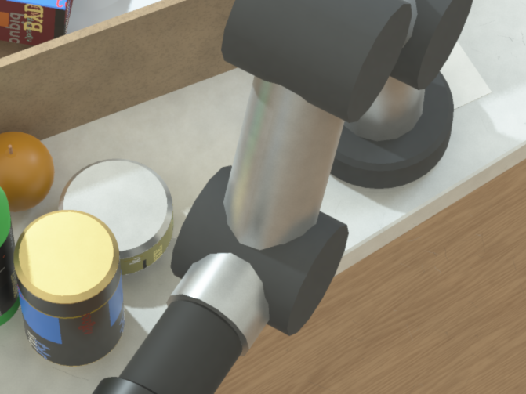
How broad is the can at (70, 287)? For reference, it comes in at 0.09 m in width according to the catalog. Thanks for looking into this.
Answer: From what you told me, 0.09 m.
